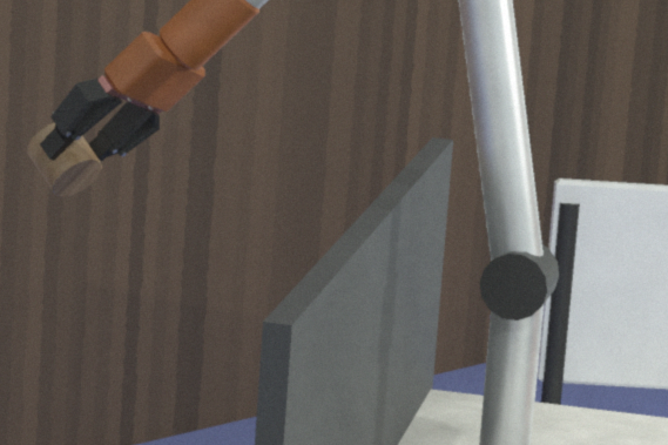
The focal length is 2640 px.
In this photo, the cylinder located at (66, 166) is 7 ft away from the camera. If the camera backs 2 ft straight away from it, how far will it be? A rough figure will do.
9 ft
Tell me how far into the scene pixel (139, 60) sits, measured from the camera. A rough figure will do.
7 ft
